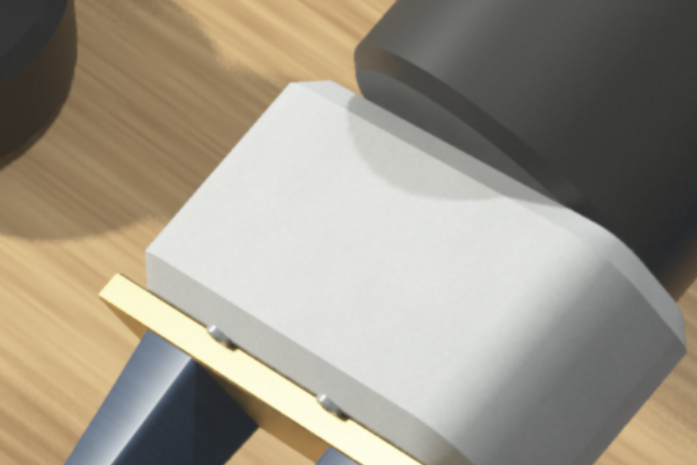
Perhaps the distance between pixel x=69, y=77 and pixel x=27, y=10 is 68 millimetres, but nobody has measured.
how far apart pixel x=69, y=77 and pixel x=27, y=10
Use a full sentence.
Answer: As the crow flies, pixel x=69, y=77 to pixel x=27, y=10 is 30 millimetres.
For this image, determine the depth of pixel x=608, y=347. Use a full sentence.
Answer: The camera depth at pixel x=608, y=347 is 799 millimetres.
